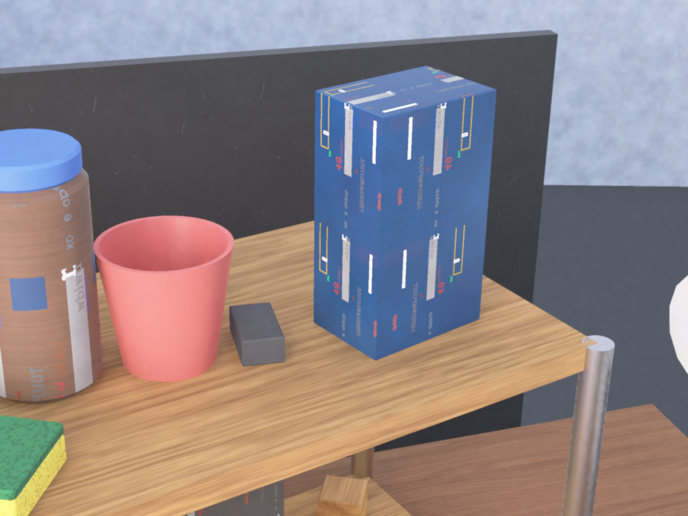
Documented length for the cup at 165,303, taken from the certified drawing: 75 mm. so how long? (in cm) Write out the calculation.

Real span = 7.5 cm (from the question)
There's nothing to calculate: the length is 7.5 cm.
